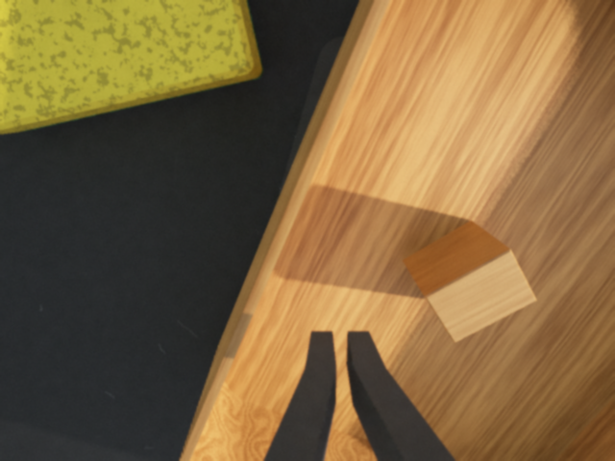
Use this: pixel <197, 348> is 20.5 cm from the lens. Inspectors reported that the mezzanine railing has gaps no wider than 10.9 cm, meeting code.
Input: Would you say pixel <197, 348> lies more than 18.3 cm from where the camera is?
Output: yes
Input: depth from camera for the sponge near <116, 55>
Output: 11.9 cm
